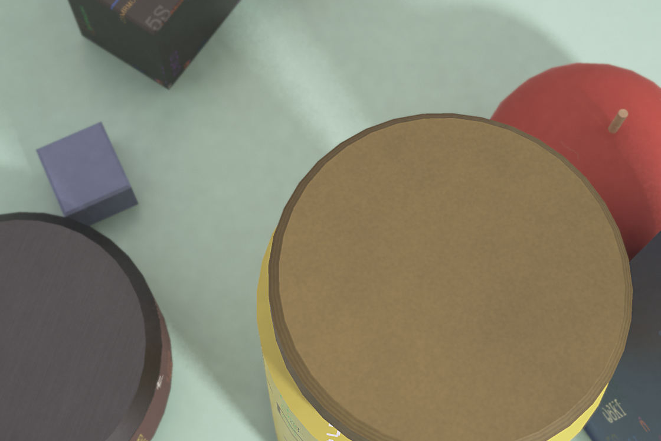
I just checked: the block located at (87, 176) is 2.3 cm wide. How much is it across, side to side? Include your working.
Actual size ~ 2.3 cm (as stated)
So the width is 2.3 cm.
